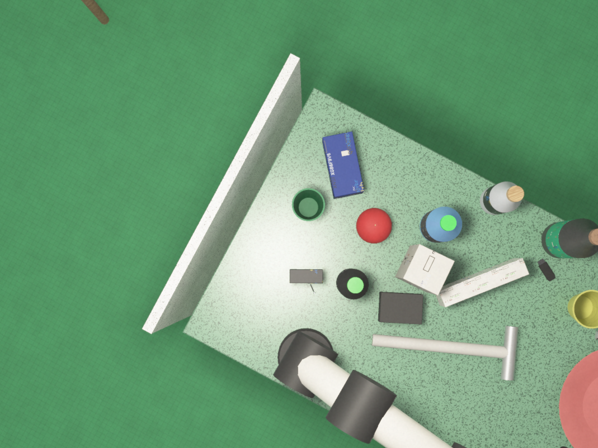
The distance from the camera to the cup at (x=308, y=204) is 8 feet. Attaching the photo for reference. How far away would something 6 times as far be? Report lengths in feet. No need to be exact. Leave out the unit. 48
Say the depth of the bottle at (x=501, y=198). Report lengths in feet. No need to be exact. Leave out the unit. 7
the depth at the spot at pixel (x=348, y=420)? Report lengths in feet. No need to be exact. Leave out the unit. 7
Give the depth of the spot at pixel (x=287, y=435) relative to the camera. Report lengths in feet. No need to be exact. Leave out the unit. 11
